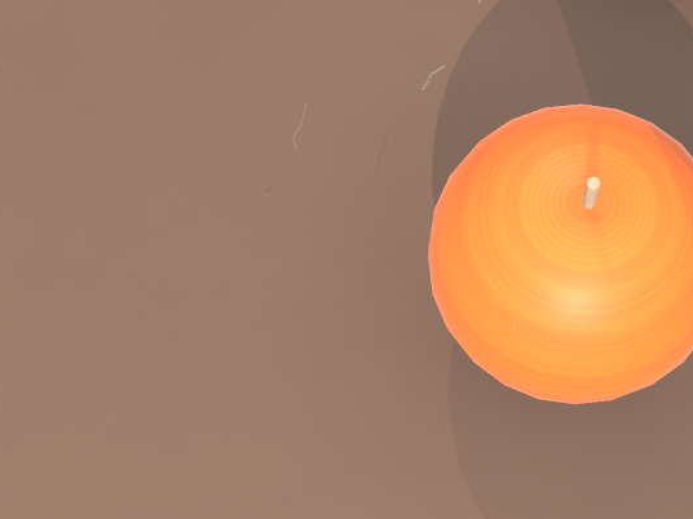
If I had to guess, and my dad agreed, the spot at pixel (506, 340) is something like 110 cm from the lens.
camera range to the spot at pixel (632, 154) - 50.8 cm
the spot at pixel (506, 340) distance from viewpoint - 50.8 cm
